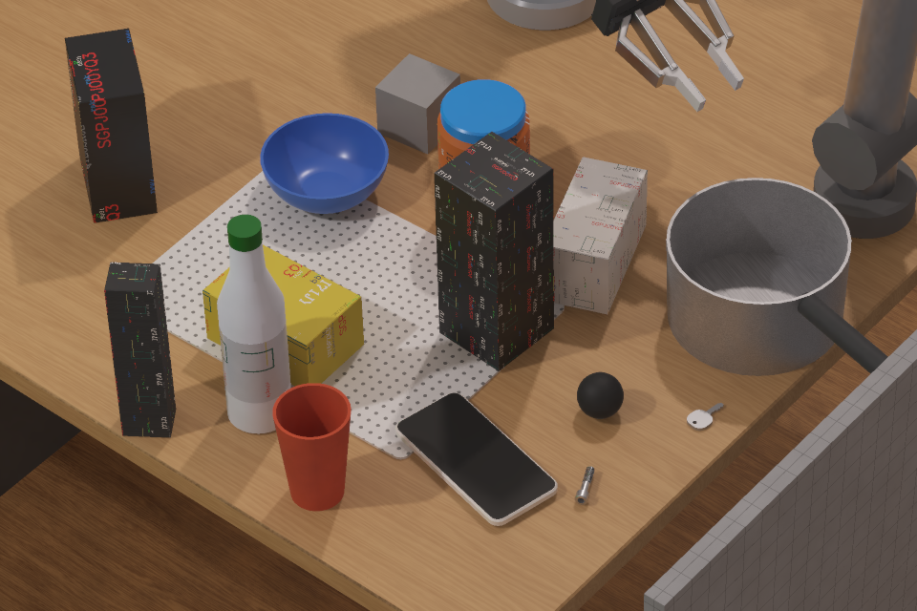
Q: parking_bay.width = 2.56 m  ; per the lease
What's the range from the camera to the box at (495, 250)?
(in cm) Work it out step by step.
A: Actual size: about 22.4 cm
Endpoints: (493, 132), (493, 367)
Size in pixels = 367 - 132 = 235 px
Focal length: about 3560 px
Depth = focal length * actual size / size in pixels = 3560 * 22.4 / 235 = 339.3 cm
